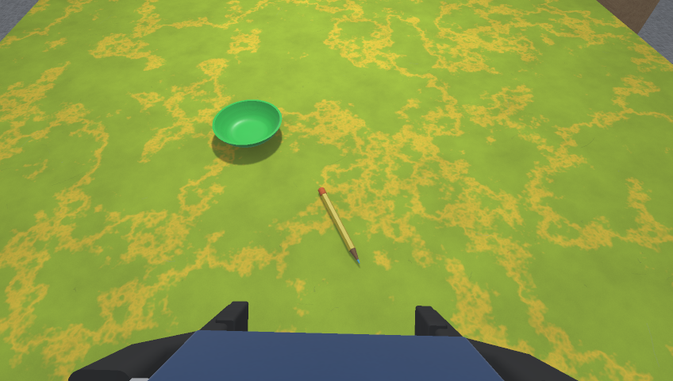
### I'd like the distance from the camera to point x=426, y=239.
approx. 0.403 m

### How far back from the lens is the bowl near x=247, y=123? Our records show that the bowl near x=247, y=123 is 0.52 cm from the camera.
That 0.52 cm doesn't fit this picture. I'd estimate 0.52 m.

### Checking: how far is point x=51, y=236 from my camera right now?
approx. 0.408 m

